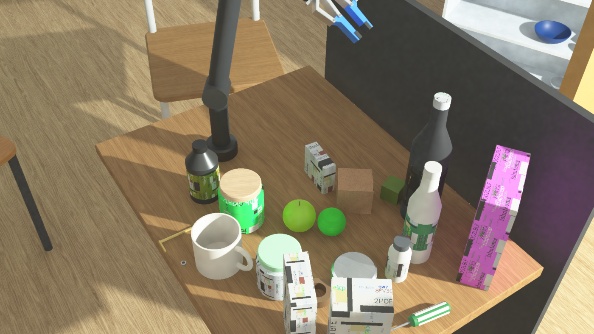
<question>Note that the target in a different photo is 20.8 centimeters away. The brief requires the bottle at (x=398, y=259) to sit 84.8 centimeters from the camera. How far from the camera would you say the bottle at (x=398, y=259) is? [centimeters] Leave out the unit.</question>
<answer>114.9</answer>
